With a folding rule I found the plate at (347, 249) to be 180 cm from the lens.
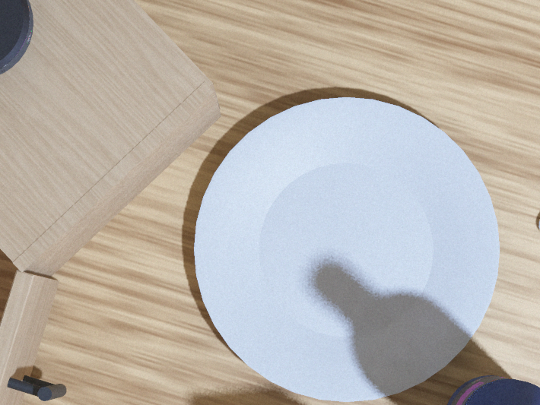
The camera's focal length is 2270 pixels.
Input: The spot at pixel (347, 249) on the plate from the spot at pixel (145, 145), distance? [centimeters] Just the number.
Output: 24
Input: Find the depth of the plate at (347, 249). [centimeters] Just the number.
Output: 180
